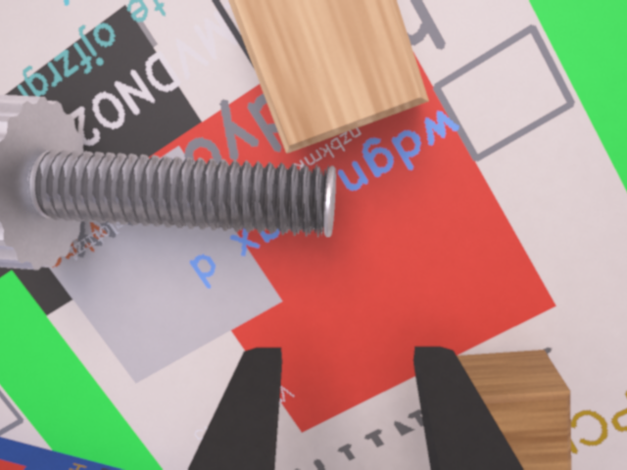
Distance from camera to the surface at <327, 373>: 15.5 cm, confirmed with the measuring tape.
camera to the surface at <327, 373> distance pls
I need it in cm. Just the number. 15.5
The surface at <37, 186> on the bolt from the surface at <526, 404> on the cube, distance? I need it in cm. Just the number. 11.7
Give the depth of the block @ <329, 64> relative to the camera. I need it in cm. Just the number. 11
